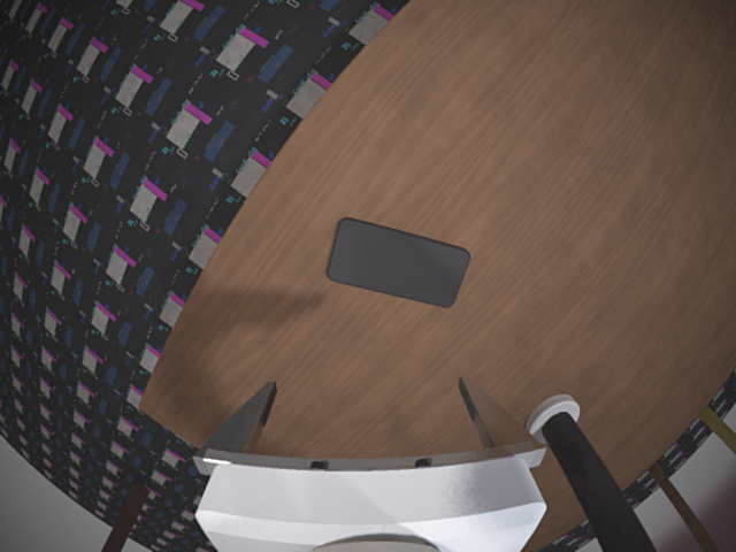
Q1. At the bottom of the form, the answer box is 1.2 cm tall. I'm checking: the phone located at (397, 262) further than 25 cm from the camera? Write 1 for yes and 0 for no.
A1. 1

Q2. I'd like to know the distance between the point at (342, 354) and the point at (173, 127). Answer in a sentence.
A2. The direct distance between the point at (342, 354) and the point at (173, 127) works out to 124.6 cm.

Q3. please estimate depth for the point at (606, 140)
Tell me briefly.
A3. The depth of the point at (606, 140) is 31 cm.

